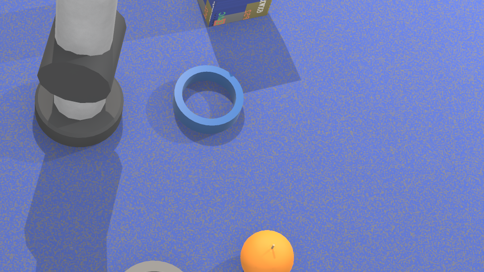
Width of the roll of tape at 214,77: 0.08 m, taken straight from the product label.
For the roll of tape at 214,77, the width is 0.08 m.
